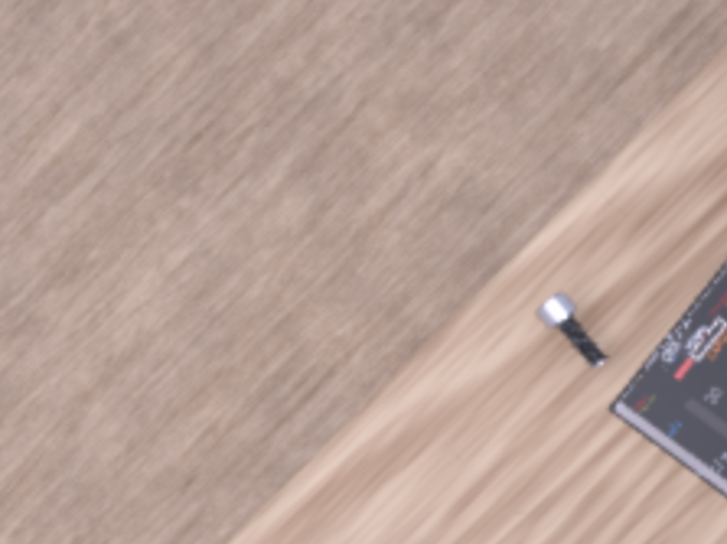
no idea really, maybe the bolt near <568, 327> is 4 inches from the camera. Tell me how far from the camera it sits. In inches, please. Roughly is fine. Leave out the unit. 21
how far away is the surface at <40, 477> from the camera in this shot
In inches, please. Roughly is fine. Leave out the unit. 52
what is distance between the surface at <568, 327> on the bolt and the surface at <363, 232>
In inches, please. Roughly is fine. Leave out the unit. 33
